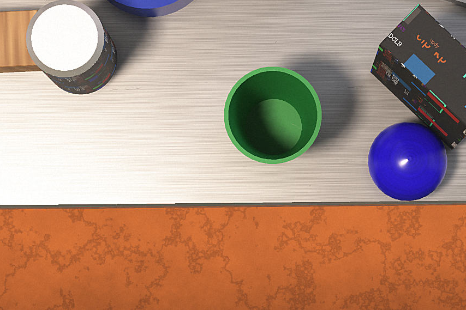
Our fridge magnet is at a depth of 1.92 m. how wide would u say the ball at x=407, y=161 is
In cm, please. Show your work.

Depth ≈ 169.3 cm
Edge pixels: (372, 143), (443, 179)
Span in the image = √((443 − 372)² + (179 − 143)²) = 80 px
Focal length ≈ 2390 px
Real span = depth × span in the image ÷ focal length = 169.3 × 80 ÷ 2390 = 5.7 cm
